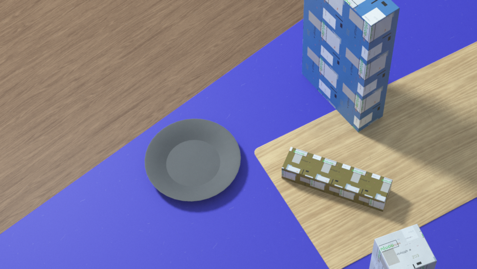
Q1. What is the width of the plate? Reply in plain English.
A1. Something like 0.18 m.

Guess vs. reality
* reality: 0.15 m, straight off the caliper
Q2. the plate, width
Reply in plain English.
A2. 0.15 m

